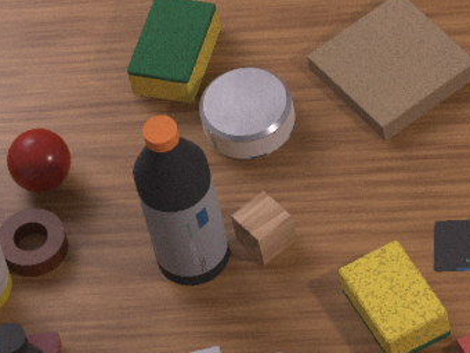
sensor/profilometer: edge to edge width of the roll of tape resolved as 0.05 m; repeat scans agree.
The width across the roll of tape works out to 0.05 m.
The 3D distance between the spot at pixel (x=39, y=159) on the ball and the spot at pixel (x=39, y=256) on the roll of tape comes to 0.08 m.
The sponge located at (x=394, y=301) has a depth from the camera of 2.64 m.
